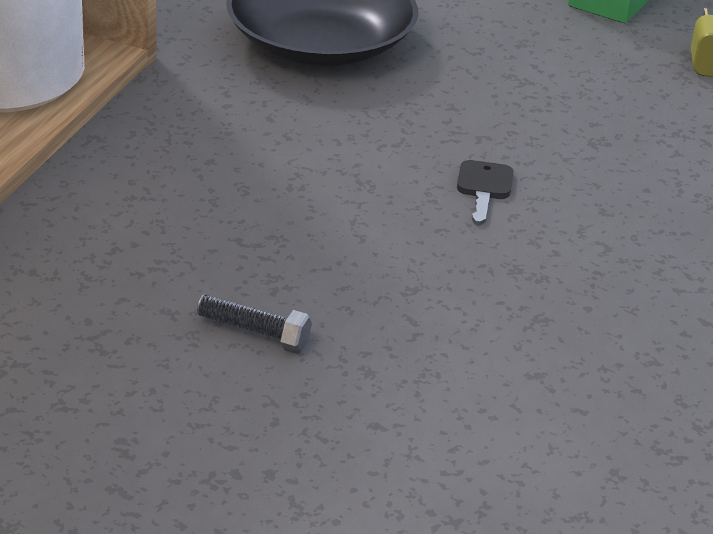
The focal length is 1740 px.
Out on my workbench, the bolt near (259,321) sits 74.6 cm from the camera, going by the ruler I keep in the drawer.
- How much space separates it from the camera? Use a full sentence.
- The bolt near (259,321) sits 74.6 cm from the camera.
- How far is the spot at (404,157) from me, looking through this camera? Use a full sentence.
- The spot at (404,157) has a depth from the camera of 87.8 cm.
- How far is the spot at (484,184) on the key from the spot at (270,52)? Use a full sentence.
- Between the spot at (484,184) on the key and the spot at (270,52), the distance is 15.2 cm.
